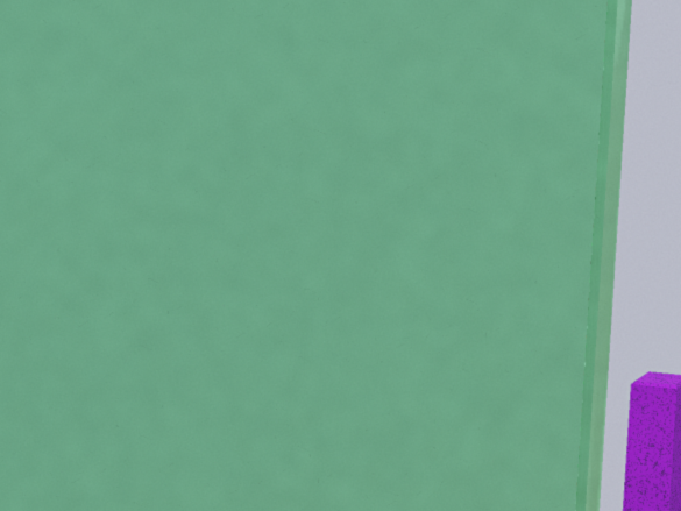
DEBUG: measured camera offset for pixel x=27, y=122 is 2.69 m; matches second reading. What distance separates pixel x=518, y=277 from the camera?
2.67 m
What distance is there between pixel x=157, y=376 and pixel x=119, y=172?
0.12 m
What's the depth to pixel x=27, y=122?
2.69 m
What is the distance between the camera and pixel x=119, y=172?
2.69 m
